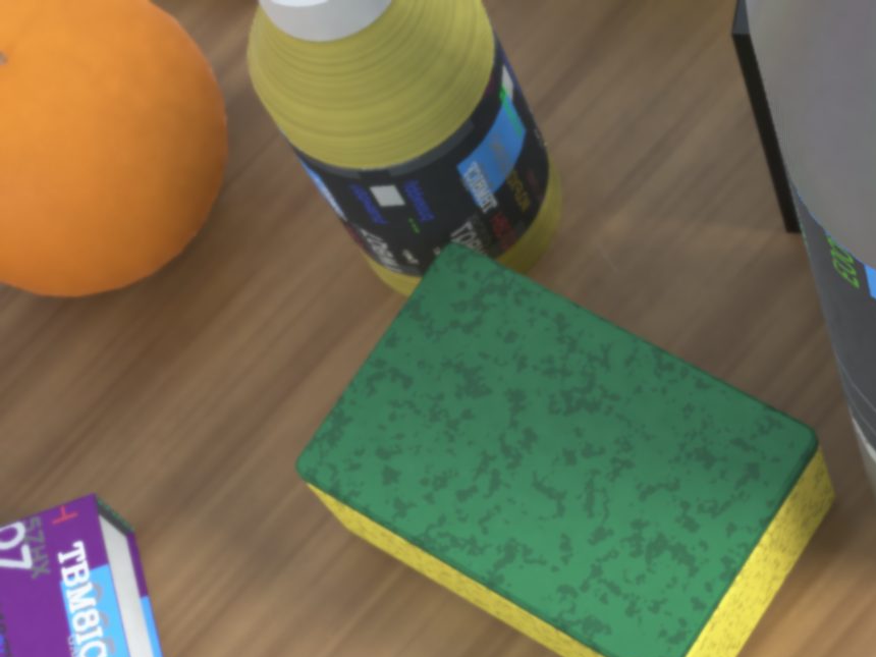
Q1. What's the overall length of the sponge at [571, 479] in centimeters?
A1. approximately 10.3 centimetres

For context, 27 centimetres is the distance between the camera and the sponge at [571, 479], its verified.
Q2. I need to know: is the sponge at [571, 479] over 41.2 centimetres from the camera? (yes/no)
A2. no

